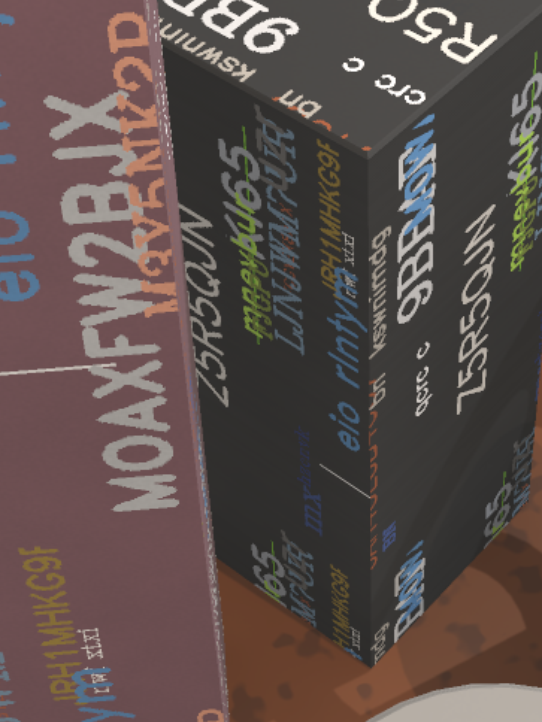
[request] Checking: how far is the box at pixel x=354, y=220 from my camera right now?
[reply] roughly 33.2 centimetres
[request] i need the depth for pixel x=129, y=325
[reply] roughly 29.1 centimetres
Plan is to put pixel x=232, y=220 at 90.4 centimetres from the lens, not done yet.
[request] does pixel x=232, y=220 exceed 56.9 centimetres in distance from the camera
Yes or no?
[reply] no
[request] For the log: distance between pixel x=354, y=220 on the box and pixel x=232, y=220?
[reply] roughly 3.5 centimetres
